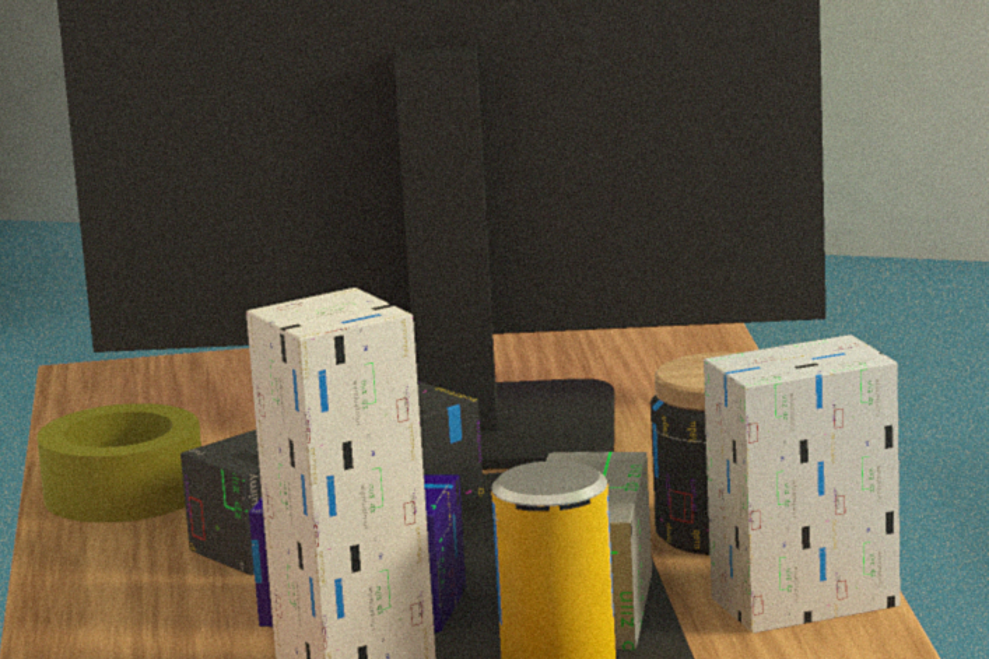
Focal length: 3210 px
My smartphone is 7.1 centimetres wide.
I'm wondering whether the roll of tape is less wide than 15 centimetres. yes
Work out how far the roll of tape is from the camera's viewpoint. 217 centimetres
